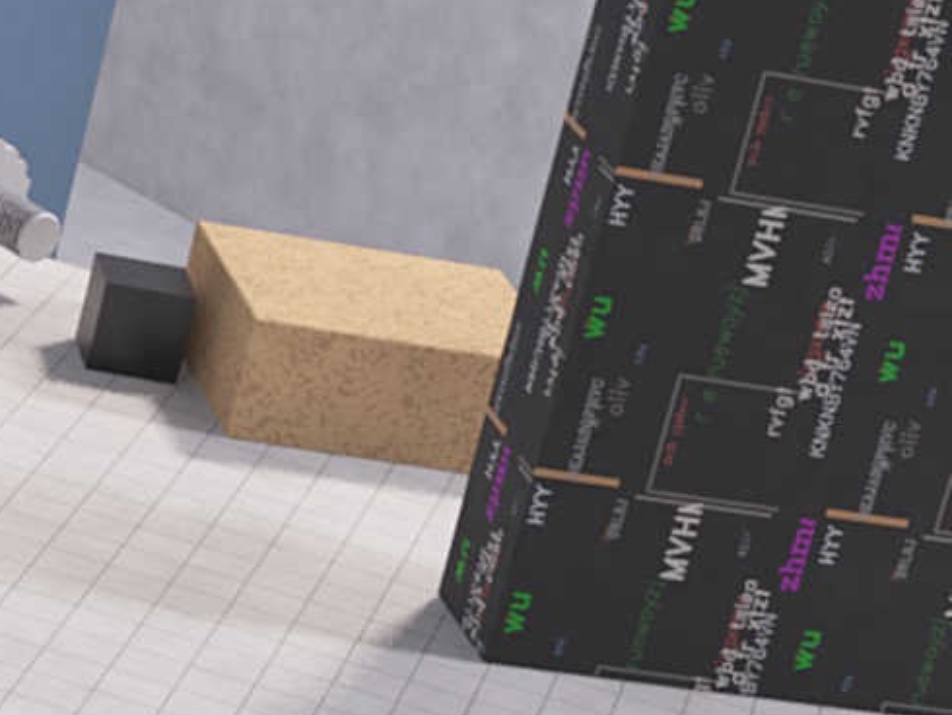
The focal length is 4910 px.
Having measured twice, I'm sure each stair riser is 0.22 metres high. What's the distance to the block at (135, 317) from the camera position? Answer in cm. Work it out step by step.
Physical size: about 4.0 cm
Opposite edges: (81, 308), (188, 328)
Apparent size = sqrt((188 - 81)^2 + (328 - 308)^2) = 109 px
Distance = focal length * physical size / apparent size = 4910 * 4.0 / 109 = 180.2 cm
